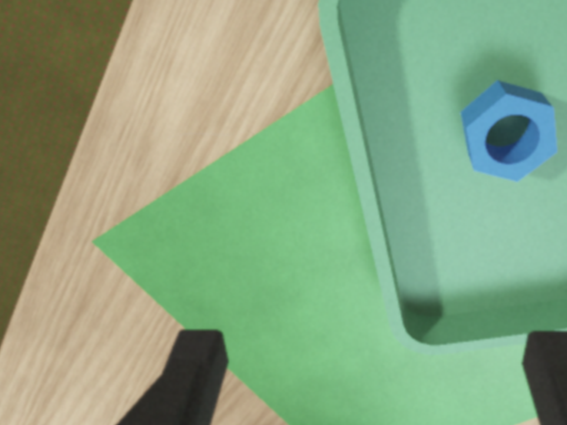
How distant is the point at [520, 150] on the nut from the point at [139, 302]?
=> Somewhere around 7.9 inches.
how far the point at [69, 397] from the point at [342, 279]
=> Roughly 7.4 inches in a straight line.
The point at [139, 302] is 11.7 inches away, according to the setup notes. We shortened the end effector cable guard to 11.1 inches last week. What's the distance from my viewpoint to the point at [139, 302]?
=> It's 11.7 inches away.
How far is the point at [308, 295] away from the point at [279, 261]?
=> I get 1 inch.
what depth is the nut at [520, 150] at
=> That's 8.4 inches.
